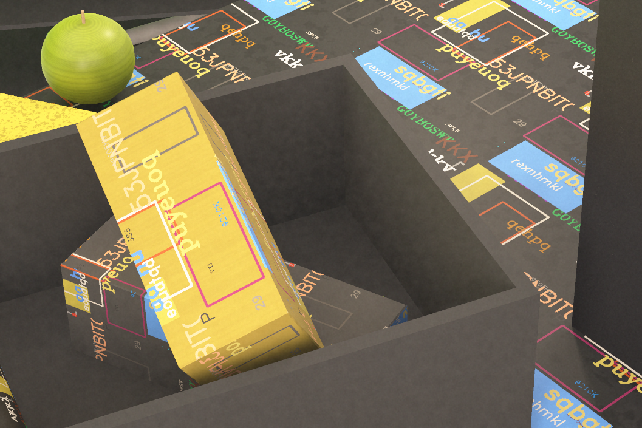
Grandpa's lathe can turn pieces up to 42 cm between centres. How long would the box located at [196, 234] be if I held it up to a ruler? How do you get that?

Depth ≈ 101.8 cm
Edge pixels: (130, 96), (256, 367)
Size in the image = sqrt((256 - 130)^2 + (367 - 96)^2) = 299 px
Focal length ≈ 1840 px
True size = depth * size in the image / focal length = 101.8 * 299 / 1840 = 16.5 cm
